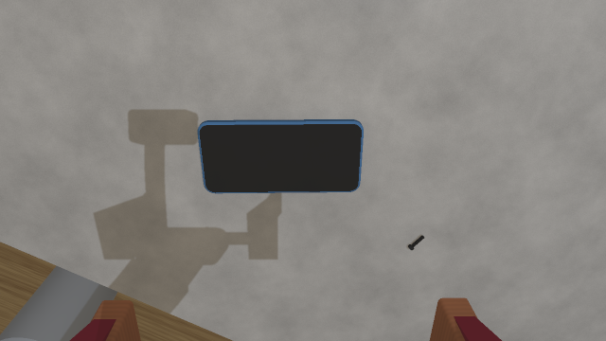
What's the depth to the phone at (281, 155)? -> 360 mm.
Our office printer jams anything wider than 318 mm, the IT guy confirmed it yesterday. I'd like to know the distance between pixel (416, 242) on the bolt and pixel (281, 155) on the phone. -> 164 mm.
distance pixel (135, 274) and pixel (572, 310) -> 477 mm.
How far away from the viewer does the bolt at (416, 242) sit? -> 407 mm.
